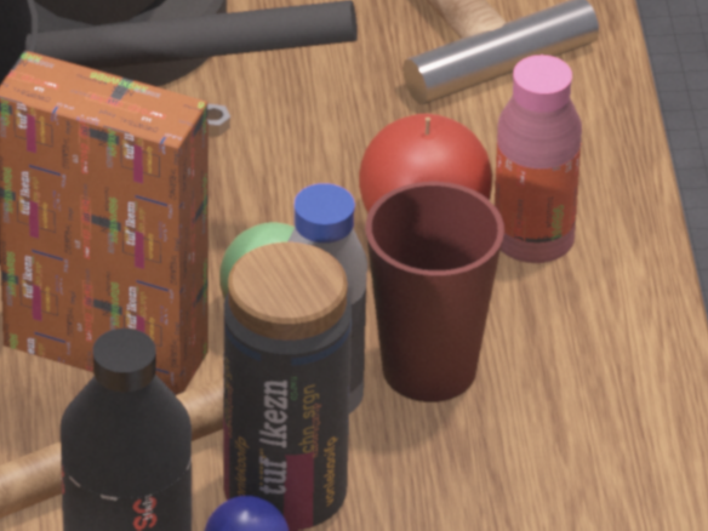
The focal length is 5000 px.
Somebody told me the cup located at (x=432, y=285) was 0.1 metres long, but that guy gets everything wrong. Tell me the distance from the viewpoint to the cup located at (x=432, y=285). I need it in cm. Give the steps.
Actual span: about 11.3 cm
Edges: (402, 395), (443, 182)
Apparent span = sqrt((443 - 402)^2 + (395 - 182)^2) = 217 px
Depth = focal length * actual span / apparent span = 5000 * 11.3 / 217 = 260.4 cm
